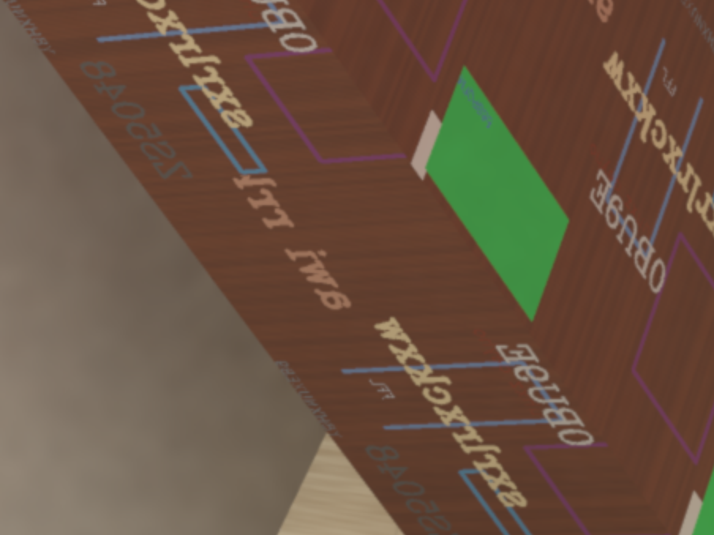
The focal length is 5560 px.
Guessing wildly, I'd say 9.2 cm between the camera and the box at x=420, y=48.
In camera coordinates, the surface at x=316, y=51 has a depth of 65.4 cm.
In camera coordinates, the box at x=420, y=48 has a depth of 67 cm.
